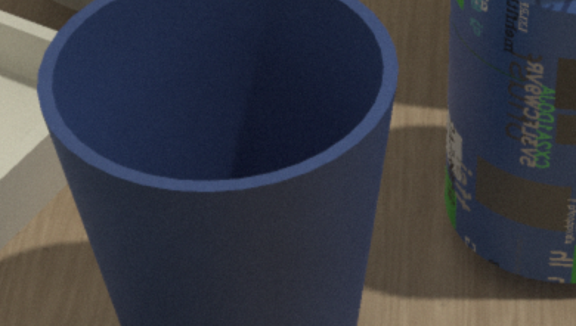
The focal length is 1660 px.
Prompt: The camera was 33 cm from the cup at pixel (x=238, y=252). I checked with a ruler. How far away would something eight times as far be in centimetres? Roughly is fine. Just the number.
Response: 264

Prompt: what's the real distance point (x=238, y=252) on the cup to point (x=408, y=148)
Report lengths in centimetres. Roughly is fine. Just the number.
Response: 13

